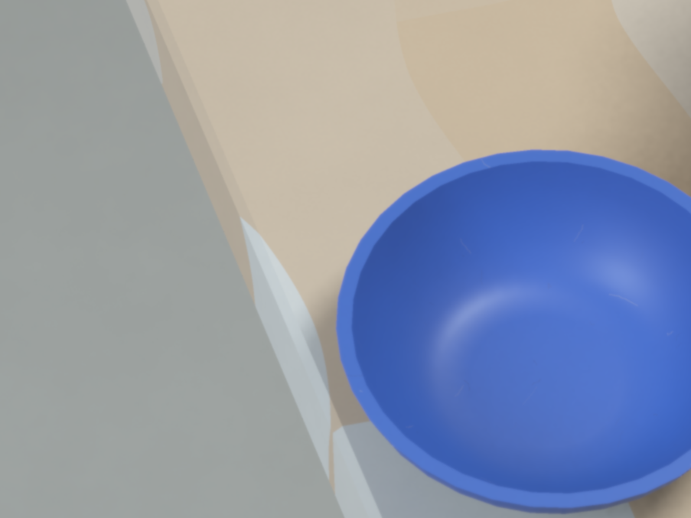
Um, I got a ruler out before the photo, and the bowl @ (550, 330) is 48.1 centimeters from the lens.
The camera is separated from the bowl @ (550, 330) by 48.1 centimeters.
